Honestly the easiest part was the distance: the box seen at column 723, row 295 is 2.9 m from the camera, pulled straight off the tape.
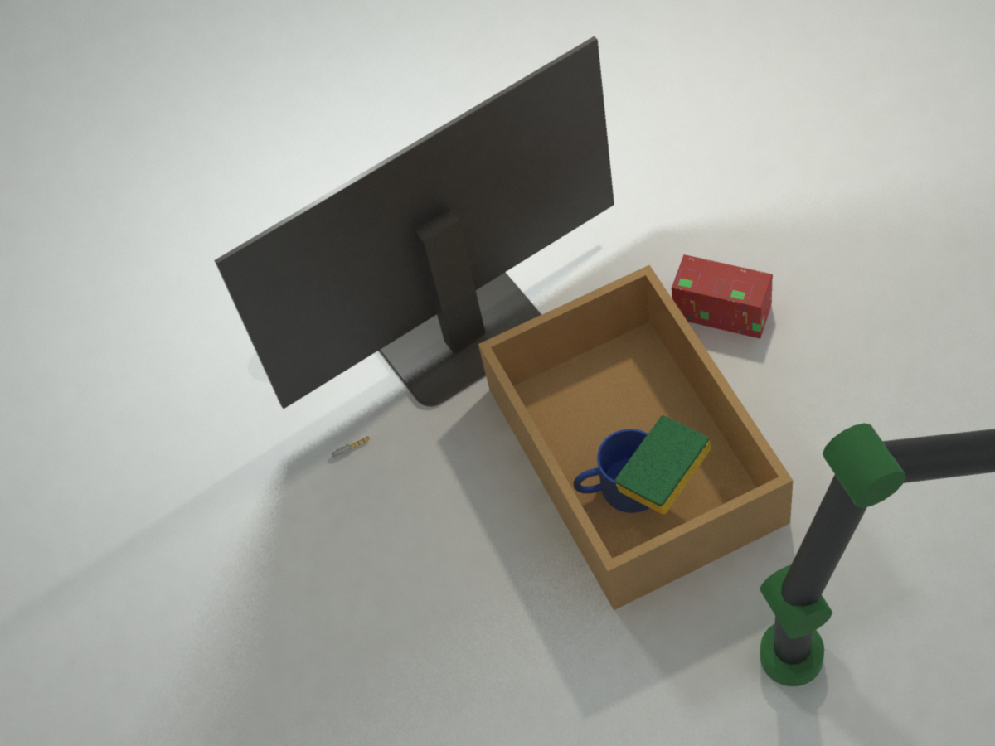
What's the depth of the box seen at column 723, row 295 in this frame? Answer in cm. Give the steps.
Depth = 290.0 cm (given)
No estimate is needed, so the answer is 290.0 cm.
